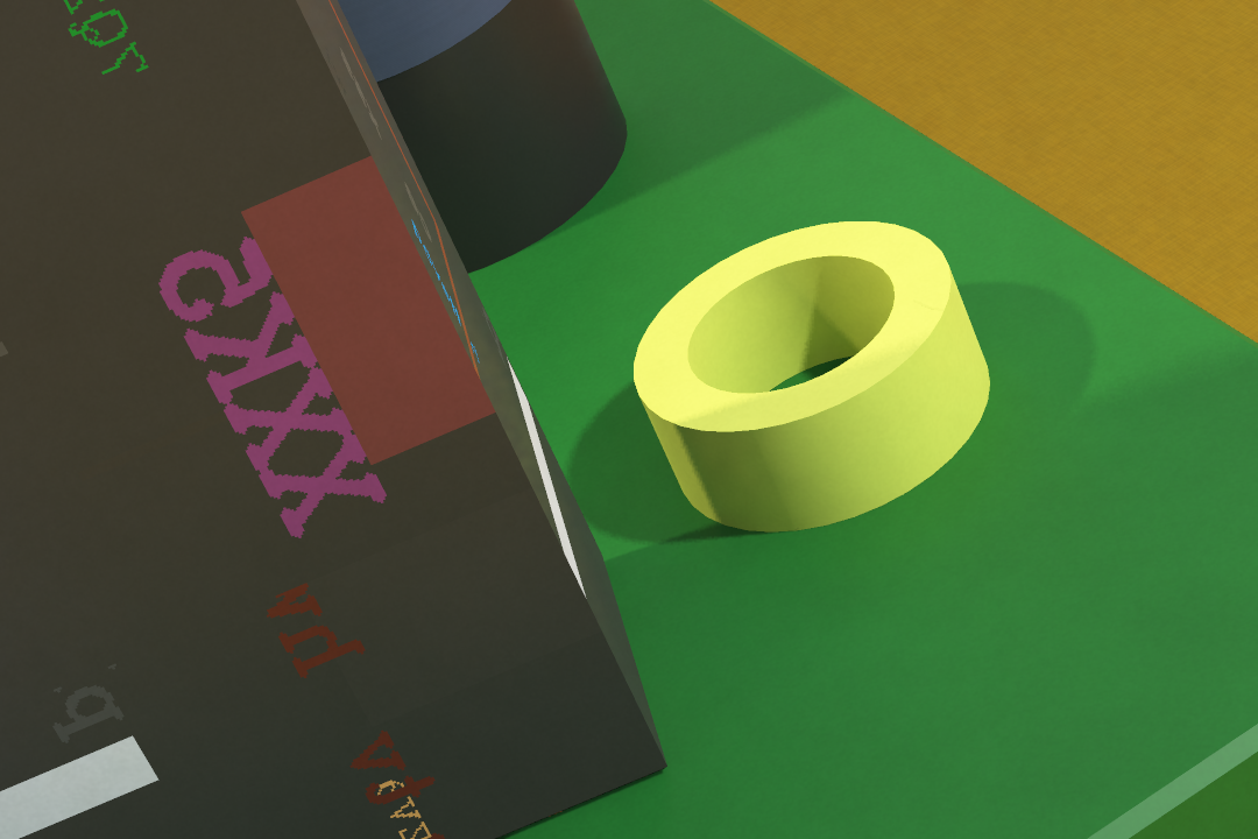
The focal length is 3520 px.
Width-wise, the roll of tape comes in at 48mm.
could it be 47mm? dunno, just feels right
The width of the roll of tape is 48mm.
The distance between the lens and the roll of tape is 495mm.
